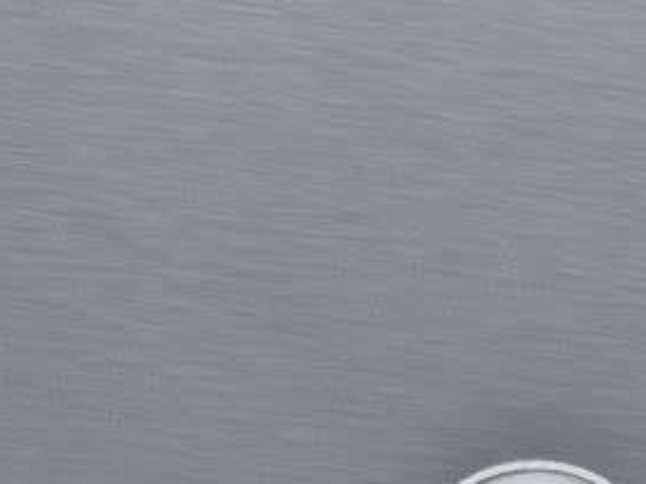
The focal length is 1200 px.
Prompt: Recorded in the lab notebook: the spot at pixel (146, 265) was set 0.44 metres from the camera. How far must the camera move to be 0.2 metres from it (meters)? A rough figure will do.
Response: 0.24

